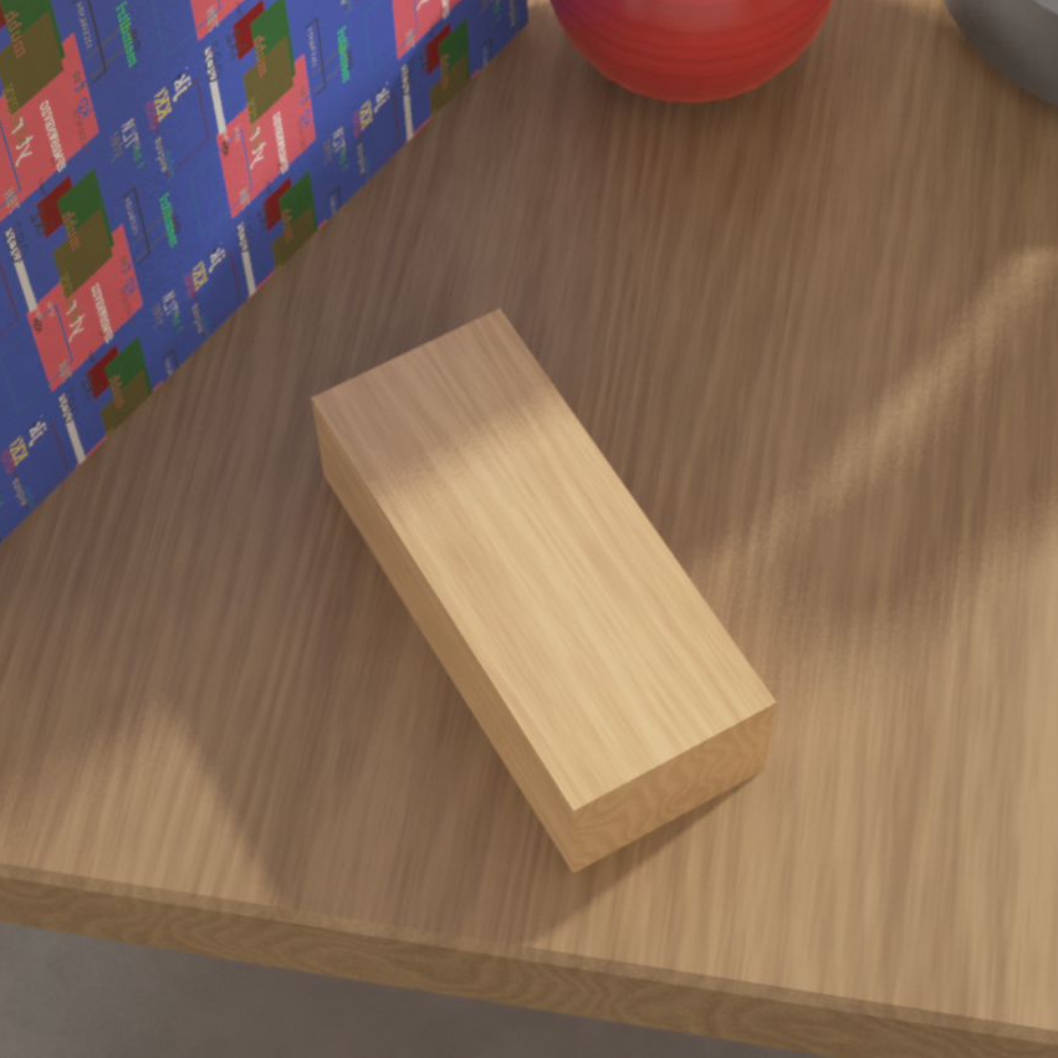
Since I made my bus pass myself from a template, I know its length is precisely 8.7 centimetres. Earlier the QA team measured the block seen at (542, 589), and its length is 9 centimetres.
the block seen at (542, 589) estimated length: 9 centimetres
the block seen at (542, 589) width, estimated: 4 centimetres
